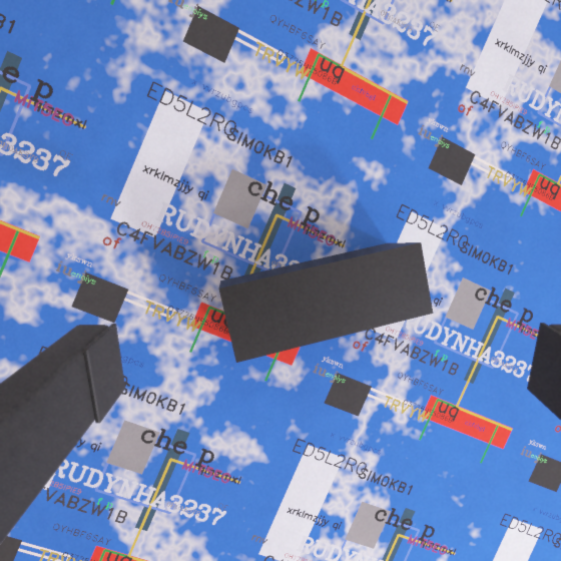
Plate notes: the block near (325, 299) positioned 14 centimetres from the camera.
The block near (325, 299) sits 14 centimetres from the camera.
